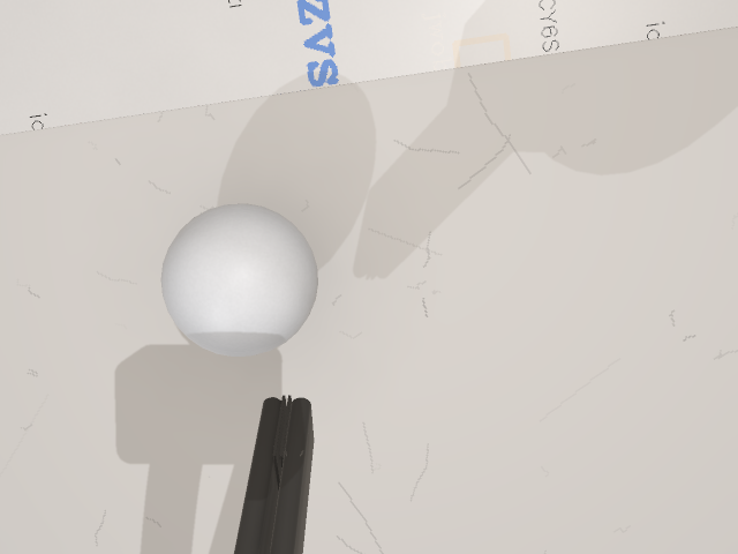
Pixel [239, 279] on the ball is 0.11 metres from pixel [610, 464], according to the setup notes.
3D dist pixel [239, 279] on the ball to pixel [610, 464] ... 0.11 metres
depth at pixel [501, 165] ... 0.144 metres
